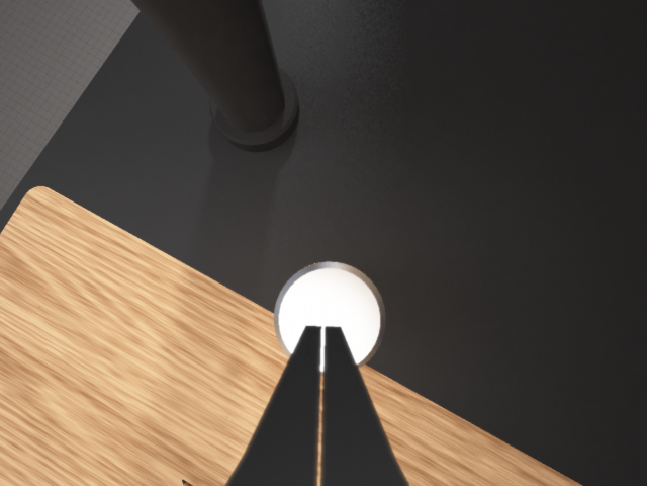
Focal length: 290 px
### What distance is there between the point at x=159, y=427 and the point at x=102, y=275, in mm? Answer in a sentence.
It comes to 159 millimetres.

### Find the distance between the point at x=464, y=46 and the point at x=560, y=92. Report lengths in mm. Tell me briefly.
Estimated: 111 millimetres.

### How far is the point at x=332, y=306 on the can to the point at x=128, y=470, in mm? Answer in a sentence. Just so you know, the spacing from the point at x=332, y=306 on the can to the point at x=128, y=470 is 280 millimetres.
I get 280 millimetres.

